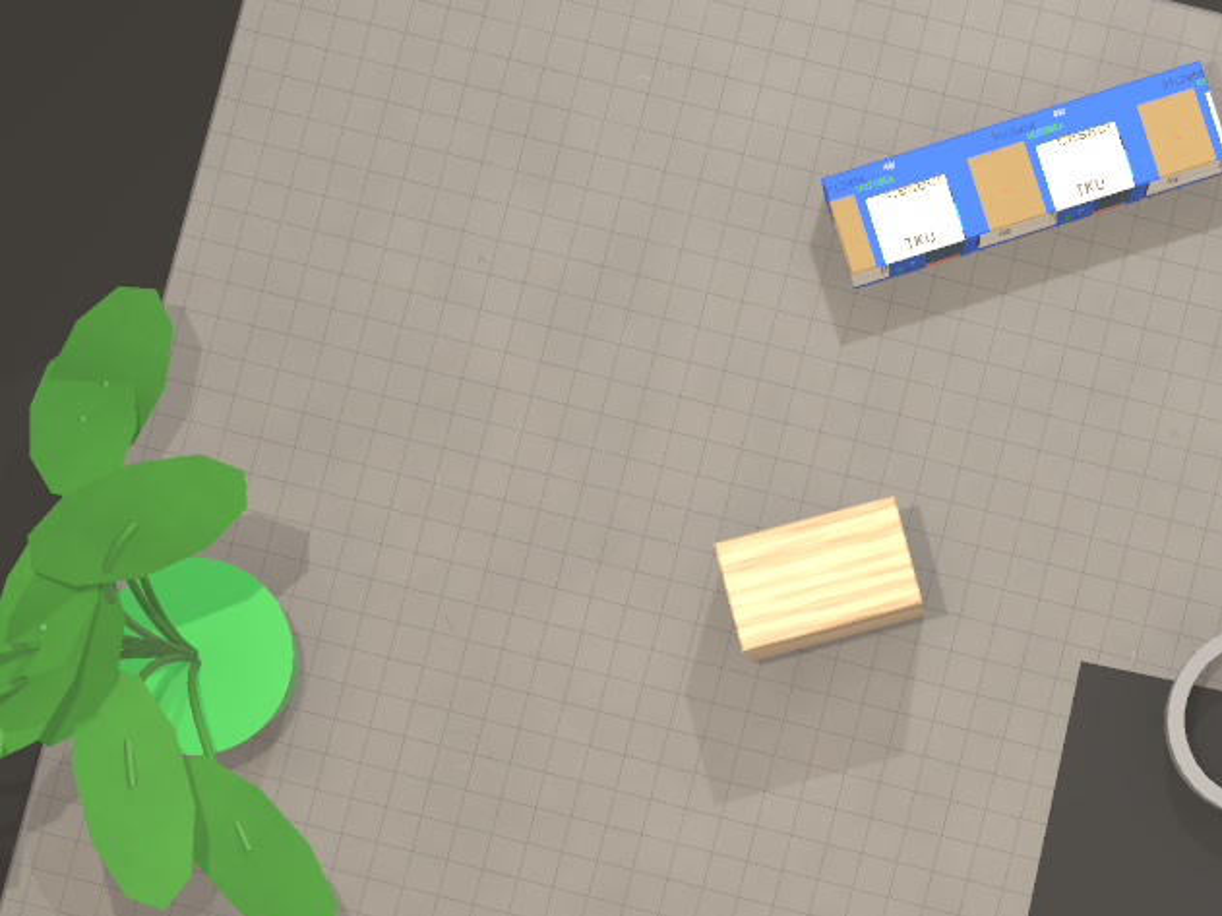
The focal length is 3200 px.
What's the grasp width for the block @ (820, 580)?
Approximately 0.06 m.
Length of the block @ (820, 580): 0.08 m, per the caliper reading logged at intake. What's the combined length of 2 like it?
It works out to 0.16 m.
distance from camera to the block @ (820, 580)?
1.39 m.
